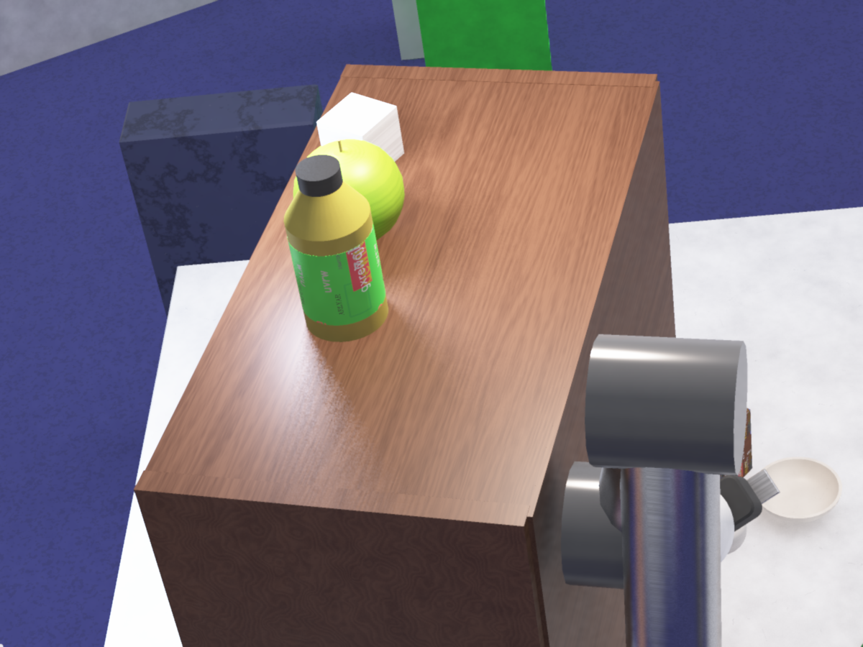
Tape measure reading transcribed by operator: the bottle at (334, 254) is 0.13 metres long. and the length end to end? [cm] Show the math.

Actual span = 13.0 cm (as stated)
There's nothing to calculate: the length is 13.0 cm.
